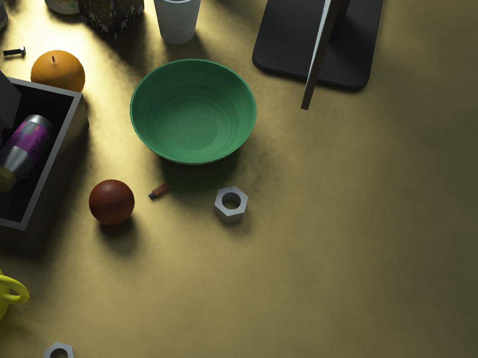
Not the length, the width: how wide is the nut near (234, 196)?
0.038 meters
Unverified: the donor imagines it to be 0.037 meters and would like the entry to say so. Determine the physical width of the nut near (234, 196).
0.038 meters
